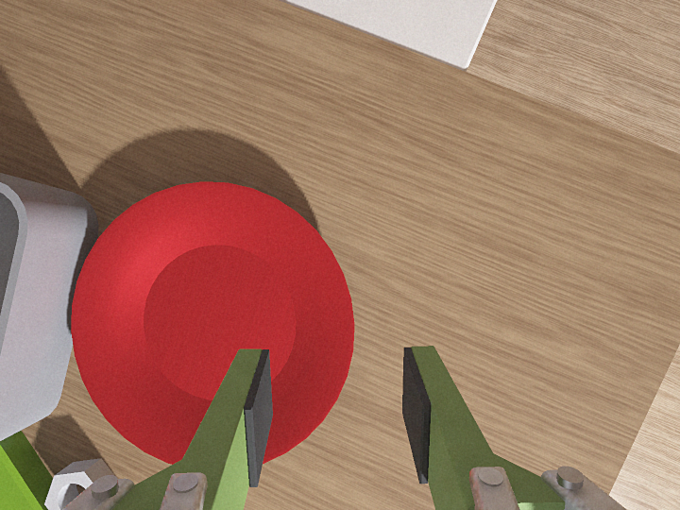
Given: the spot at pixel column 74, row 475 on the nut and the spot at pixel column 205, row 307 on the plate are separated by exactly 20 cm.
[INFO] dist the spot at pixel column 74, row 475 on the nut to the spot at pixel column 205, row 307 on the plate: 20 cm
